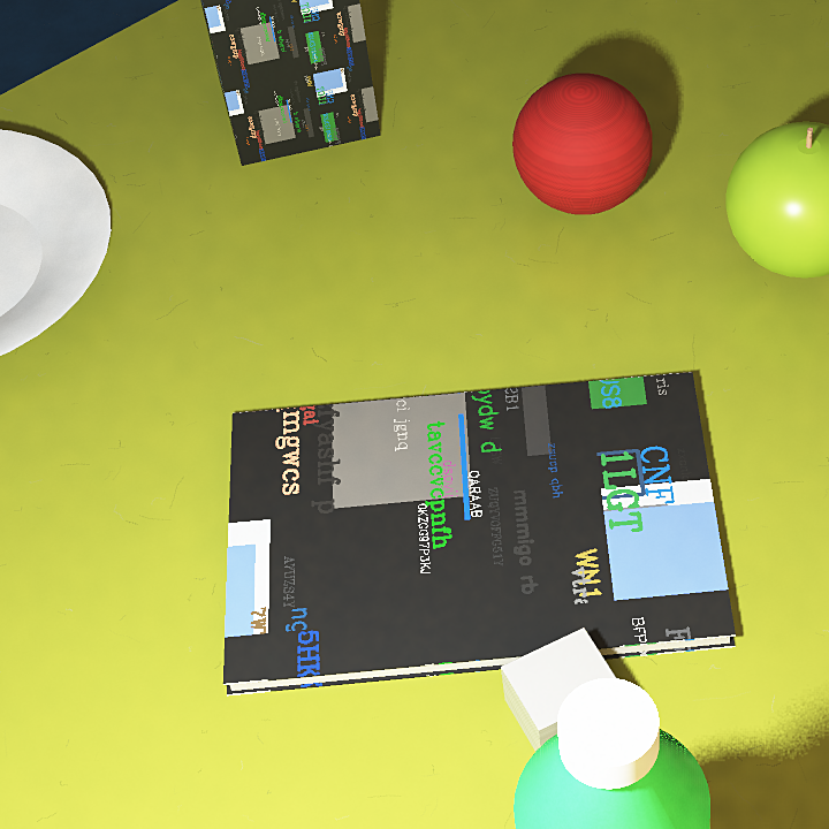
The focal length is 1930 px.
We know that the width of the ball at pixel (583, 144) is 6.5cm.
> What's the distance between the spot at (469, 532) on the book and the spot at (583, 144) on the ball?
It comes to 19.6cm.
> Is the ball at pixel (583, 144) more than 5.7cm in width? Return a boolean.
True
